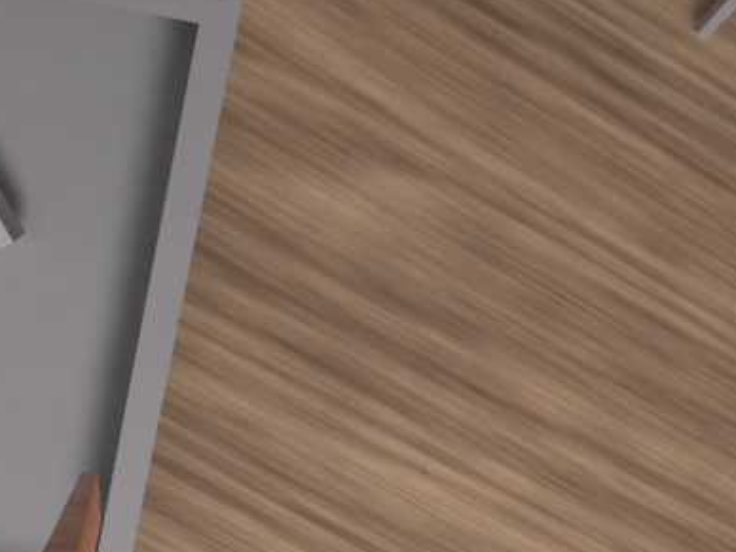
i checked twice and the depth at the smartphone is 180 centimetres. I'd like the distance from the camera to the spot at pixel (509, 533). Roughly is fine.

29 centimetres

